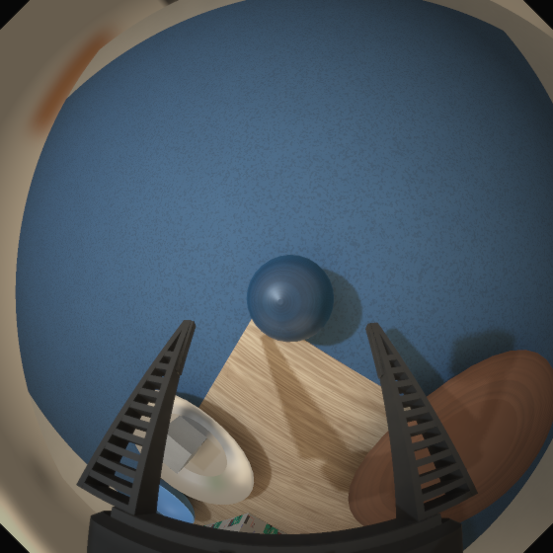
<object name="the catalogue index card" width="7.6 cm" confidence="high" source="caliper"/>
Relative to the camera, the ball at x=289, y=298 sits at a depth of 12 cm.
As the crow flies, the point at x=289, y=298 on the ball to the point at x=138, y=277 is 19 cm.
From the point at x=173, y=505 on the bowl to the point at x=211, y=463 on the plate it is 18 cm.
